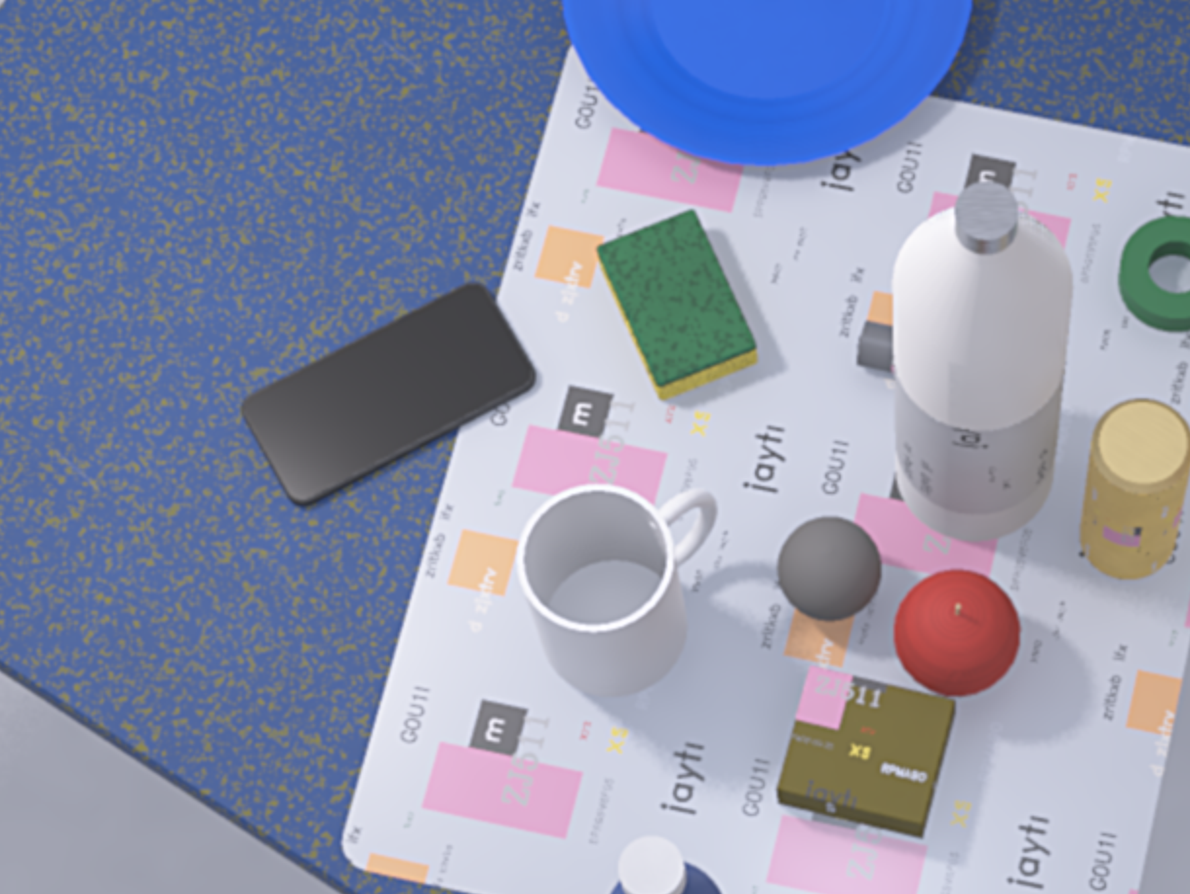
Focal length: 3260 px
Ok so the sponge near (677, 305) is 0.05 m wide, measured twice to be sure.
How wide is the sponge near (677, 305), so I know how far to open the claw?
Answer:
0.05 m
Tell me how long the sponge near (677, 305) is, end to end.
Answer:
0.08 m
